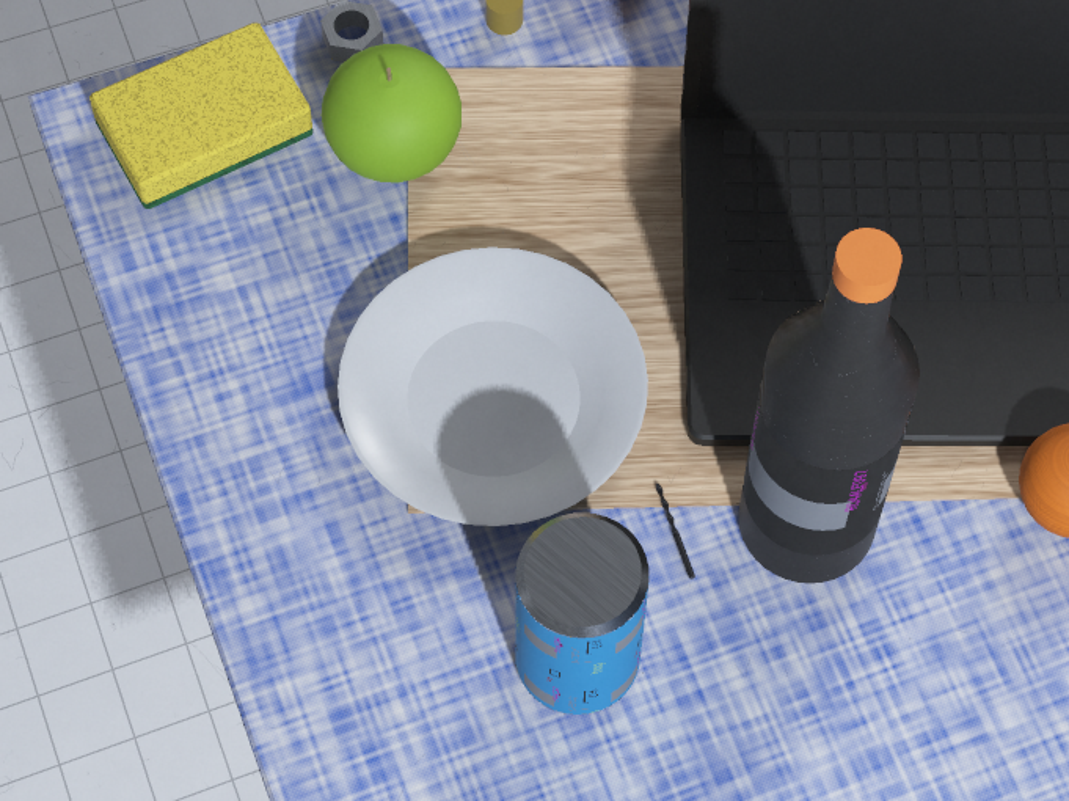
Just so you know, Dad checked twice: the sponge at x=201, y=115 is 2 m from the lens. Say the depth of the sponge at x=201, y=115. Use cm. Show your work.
Distance from the camera = 200.0 cm (given)
So the depth is 200.0 cm.
